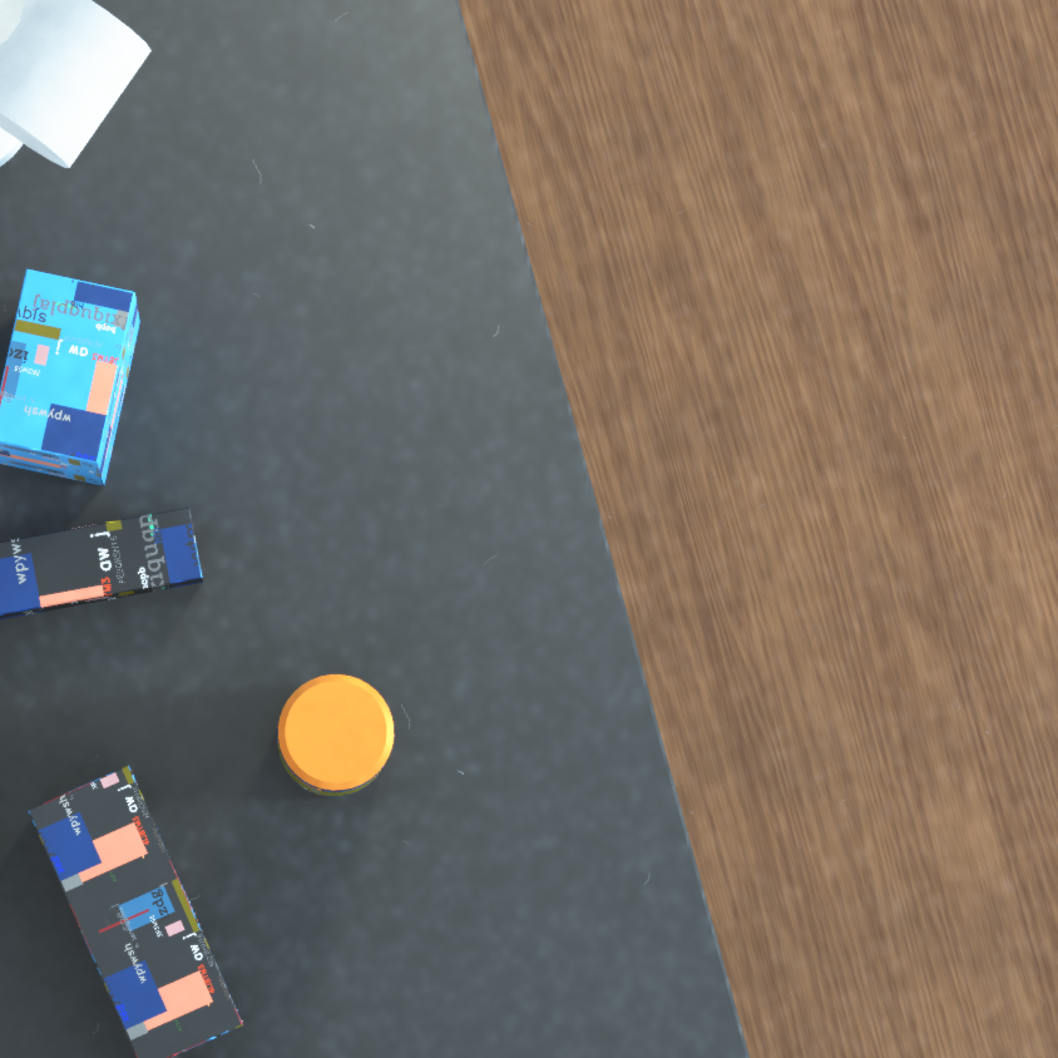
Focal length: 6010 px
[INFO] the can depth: 3.4 m
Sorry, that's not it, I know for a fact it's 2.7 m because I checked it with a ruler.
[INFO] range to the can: 2.7 m
